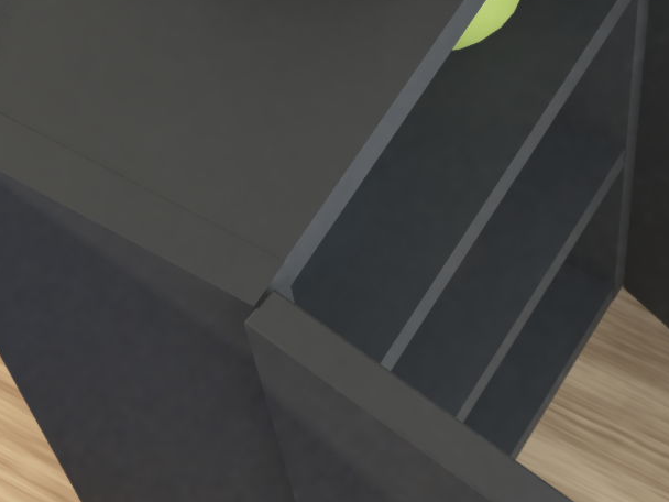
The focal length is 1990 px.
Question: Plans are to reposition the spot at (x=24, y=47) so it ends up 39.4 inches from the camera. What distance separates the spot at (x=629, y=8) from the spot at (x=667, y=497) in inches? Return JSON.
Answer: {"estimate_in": 11.8}

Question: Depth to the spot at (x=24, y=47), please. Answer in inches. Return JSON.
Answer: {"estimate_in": 25.3}

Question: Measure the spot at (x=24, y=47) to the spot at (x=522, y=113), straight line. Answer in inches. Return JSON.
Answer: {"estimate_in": 8.9}

